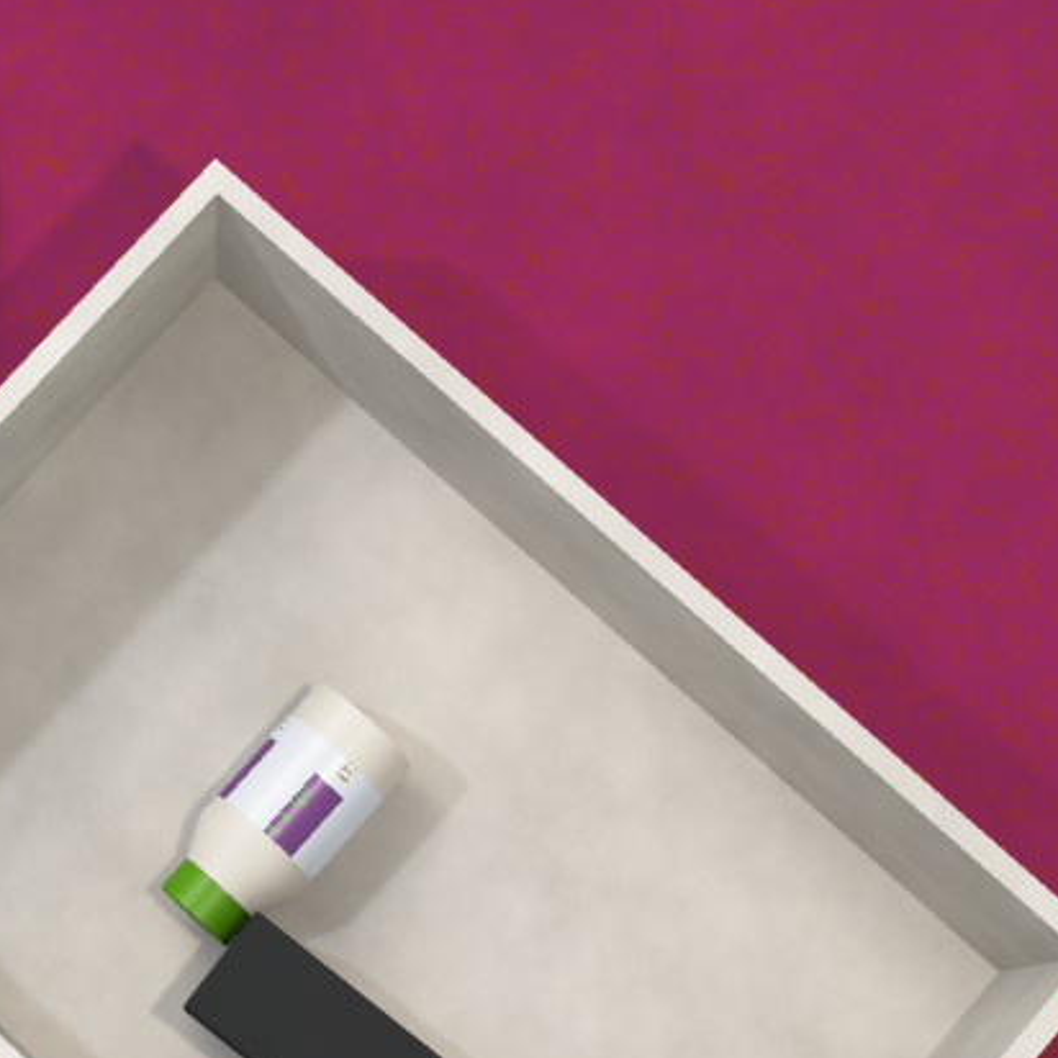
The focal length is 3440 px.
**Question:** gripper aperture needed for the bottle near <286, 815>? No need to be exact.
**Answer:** 4 centimetres

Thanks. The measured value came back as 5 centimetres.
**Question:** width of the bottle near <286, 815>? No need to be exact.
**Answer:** 5 centimetres

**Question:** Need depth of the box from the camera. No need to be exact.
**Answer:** 133 centimetres

